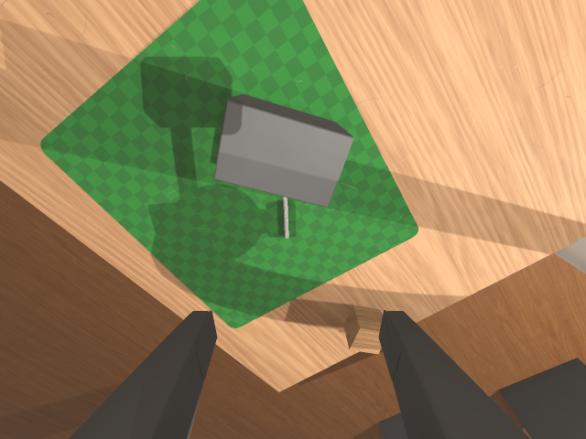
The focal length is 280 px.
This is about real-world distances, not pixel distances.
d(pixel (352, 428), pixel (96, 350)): 1.635 meters
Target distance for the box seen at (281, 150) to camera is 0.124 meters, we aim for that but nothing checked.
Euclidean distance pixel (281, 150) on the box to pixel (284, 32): 0.112 meters
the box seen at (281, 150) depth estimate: 0.196 meters
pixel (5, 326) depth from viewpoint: 1.376 meters
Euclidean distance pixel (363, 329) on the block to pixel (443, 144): 0.223 meters
